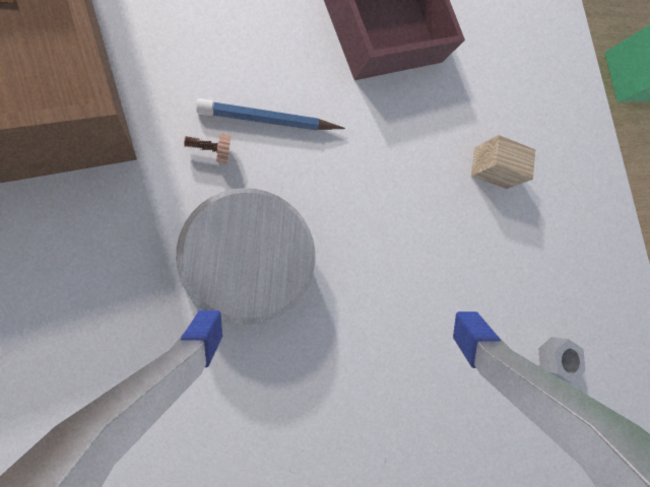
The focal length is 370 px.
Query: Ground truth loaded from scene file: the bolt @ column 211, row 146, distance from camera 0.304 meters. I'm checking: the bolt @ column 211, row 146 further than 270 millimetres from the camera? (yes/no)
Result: Yes.
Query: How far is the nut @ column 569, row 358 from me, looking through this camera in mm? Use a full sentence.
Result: Seen from the camera, the nut @ column 569, row 358 lies at a depth of 398 millimetres.
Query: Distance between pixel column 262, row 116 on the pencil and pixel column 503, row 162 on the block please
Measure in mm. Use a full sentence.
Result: From pixel column 262, row 116 on the pencil to pixel column 503, row 162 on the block it is 238 millimetres.
